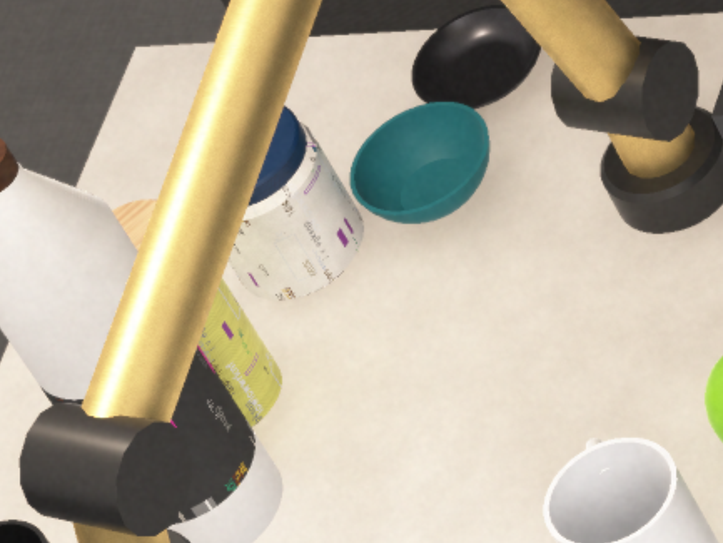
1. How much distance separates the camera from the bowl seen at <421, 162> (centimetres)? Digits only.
314
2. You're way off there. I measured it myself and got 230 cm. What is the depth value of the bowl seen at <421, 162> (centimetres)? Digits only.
230
